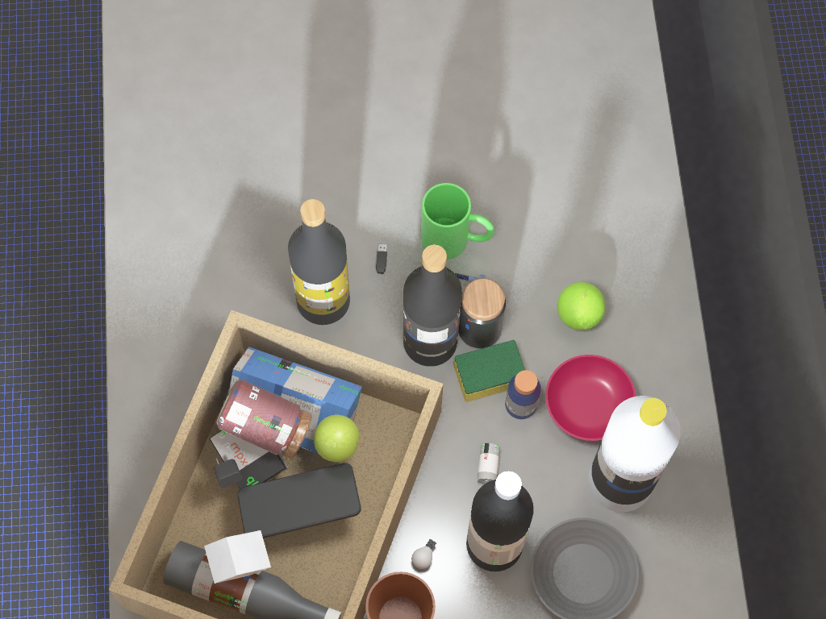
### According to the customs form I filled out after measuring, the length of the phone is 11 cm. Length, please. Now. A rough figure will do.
11 cm

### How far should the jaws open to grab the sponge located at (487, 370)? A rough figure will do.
5 cm

